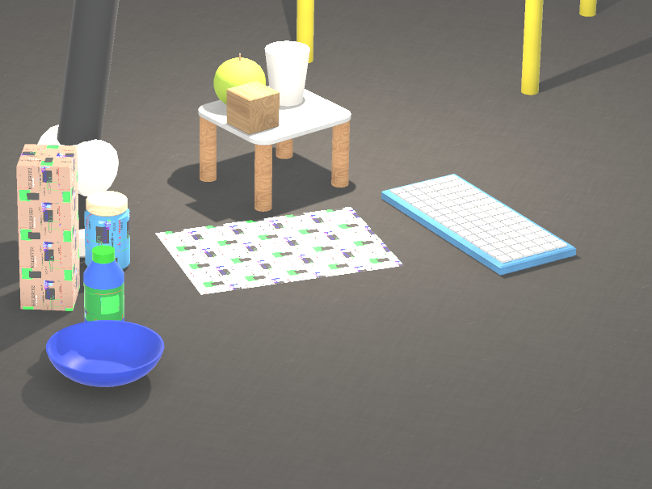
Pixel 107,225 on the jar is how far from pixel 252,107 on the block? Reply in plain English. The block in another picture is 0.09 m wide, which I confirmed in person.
Between pixel 252,107 on the block and pixel 107,225 on the jar, the distance is 0.32 m.

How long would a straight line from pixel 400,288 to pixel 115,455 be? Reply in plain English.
The Euclidean distance from pixel 400,288 to pixel 115,455 measures 0.6 m.

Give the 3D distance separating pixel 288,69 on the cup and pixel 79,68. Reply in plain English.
The Euclidean distance from pixel 288,69 on the cup to pixel 79,68 measures 0.39 m.

